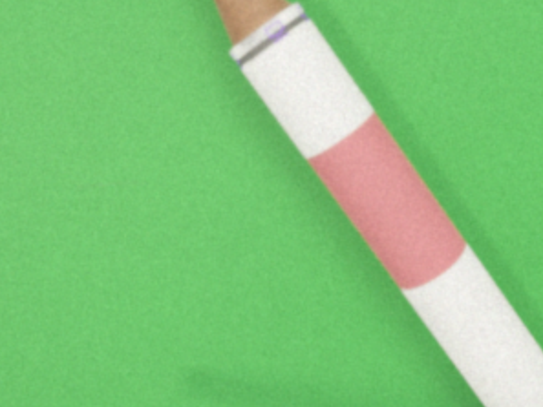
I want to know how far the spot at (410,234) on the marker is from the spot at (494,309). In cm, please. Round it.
approximately 2 centimetres
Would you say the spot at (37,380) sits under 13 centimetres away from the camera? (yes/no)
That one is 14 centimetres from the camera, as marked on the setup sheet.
no
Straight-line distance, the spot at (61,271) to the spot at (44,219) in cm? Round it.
approximately 1 centimetre
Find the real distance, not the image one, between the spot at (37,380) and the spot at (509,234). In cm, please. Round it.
approximately 9 centimetres
